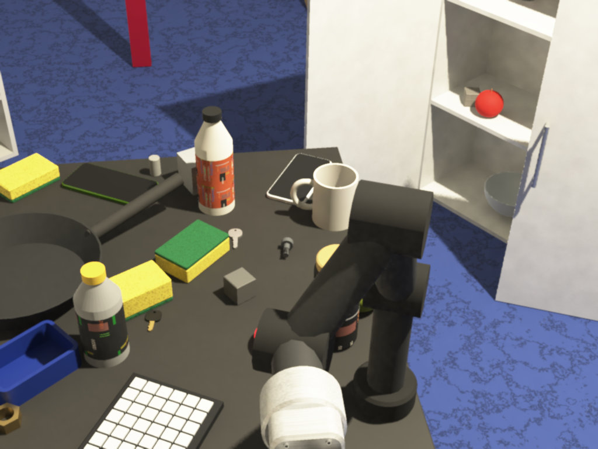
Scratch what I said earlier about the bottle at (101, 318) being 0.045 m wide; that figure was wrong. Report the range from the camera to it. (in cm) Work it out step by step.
Real size ≈ 6.0 cm
Edge pixels: (76, 318), (124, 310)
Apparent size = √((124 - 76)² + (318 - 310)²) = 49 px
Focal length ≈ 840 px
Distance from the camera = focal length · real size / apparent size = 840 · 6.0 / 49 = 102.9 cm
